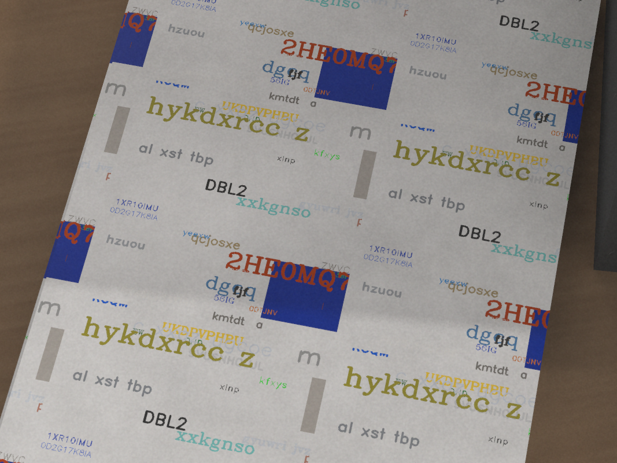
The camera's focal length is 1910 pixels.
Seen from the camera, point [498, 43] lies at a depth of 0.559 m.
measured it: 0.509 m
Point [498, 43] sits 0.509 m from the camera.
